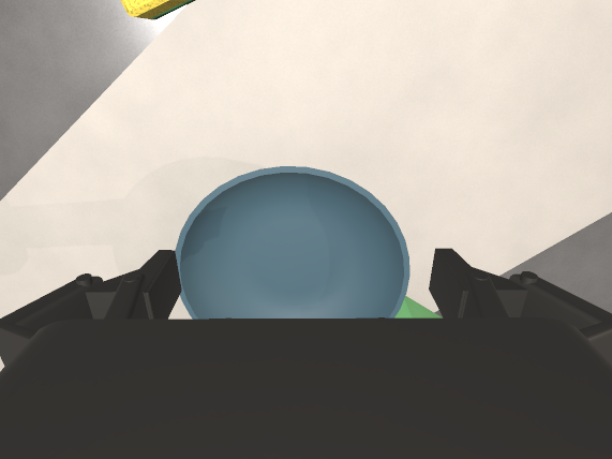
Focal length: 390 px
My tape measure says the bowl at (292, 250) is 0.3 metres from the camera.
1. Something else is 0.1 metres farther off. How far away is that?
0.4 metres
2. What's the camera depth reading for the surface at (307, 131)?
about 0.266 metres
